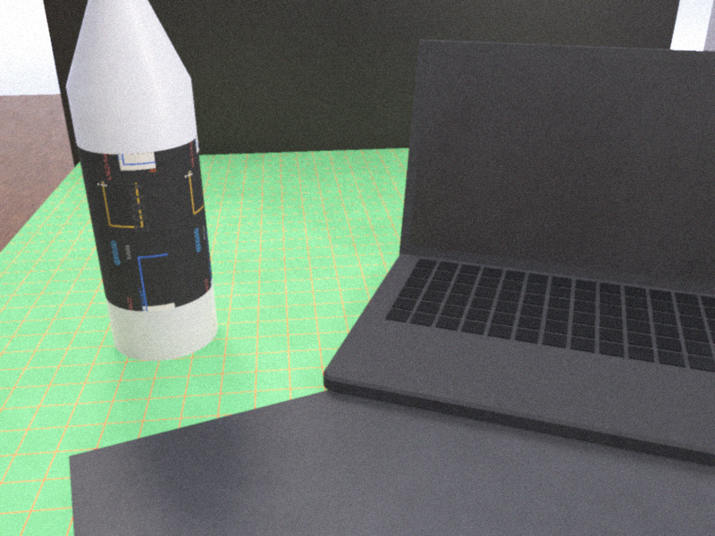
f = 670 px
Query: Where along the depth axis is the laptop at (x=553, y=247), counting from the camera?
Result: Roughly 567 mm
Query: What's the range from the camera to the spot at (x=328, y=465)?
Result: Roughly 379 mm
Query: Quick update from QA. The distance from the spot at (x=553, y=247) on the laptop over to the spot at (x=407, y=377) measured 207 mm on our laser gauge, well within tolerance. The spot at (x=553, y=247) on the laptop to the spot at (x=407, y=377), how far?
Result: 207 mm
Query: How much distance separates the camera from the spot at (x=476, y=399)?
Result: Roughly 414 mm
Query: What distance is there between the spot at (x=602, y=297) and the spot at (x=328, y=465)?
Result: Roughly 273 mm
